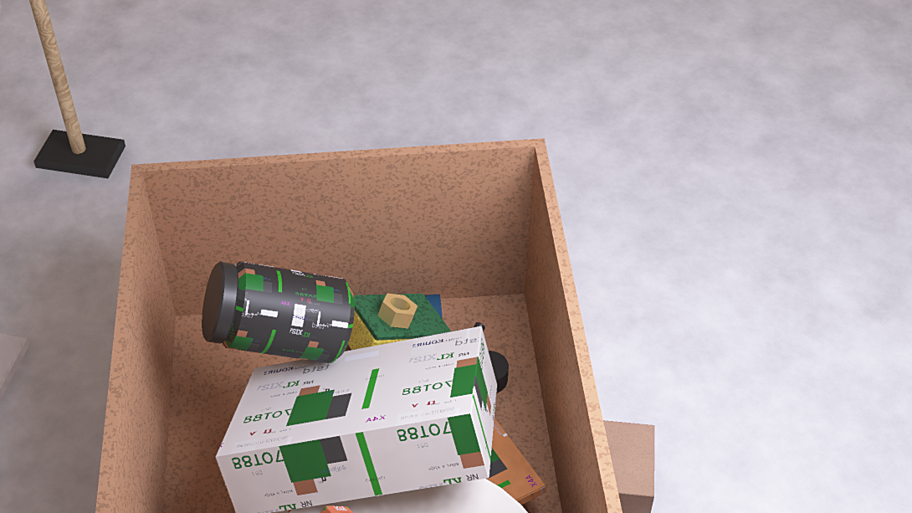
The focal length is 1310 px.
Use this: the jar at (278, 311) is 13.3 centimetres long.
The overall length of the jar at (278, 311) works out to 13.3 centimetres.
